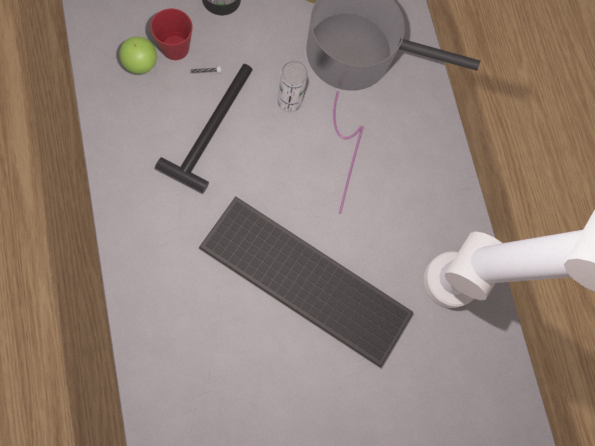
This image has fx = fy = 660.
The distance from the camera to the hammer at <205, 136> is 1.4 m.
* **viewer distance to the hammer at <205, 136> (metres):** 1.4
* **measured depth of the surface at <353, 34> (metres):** 1.52
